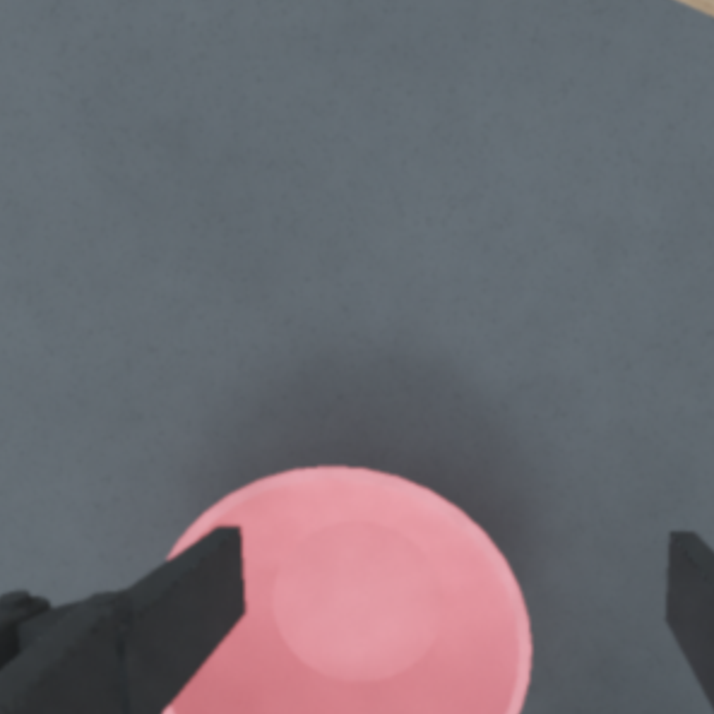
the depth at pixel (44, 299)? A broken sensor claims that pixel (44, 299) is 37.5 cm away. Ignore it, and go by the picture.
approximately 20.6 cm
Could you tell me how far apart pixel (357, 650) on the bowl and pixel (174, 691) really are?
approximately 8.5 cm
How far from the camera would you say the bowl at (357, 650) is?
approximately 19.4 cm
